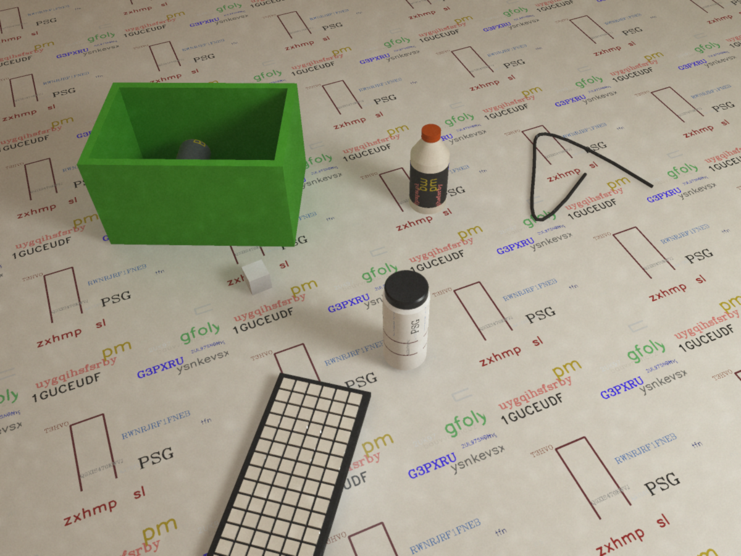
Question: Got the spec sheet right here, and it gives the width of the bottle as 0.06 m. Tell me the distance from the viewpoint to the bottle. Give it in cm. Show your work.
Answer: Physical size = 6.0 cm (your figure)
Edges: (410, 168), (448, 169)
Size in pixels = sqrt((448 - 410)^2 + (169 - 168)^2) = 38 px
Focal length: about 730 px
Distance = focal length * physical size / size in pixels = 730 * 6.0 / 38 = 115.3 cm
